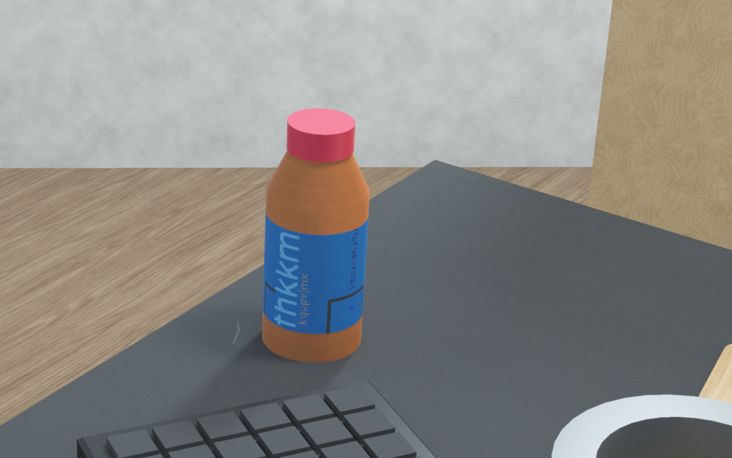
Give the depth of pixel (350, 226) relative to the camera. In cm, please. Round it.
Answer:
76 centimeters
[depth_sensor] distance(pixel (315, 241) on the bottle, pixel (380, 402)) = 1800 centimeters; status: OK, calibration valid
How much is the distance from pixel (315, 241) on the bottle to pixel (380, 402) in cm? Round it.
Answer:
It looks closer to 8 centimeters, so I'd double-check that 1800 centimeters.
